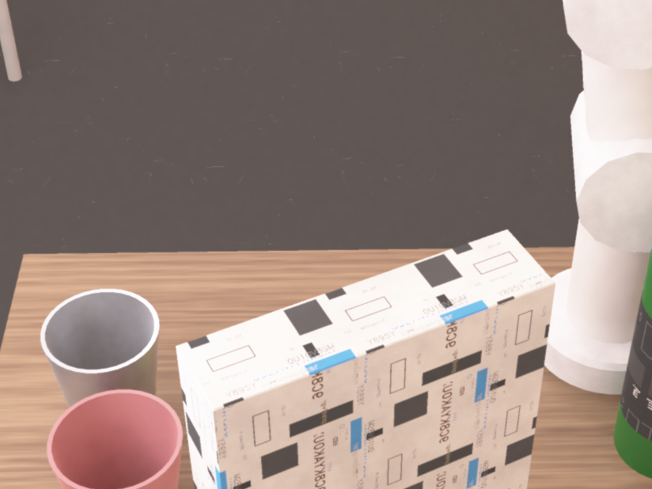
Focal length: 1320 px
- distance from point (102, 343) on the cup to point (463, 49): 1952 millimetres.
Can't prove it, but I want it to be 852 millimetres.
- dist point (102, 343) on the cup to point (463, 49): 1952 millimetres.
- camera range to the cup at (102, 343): 1022 millimetres.
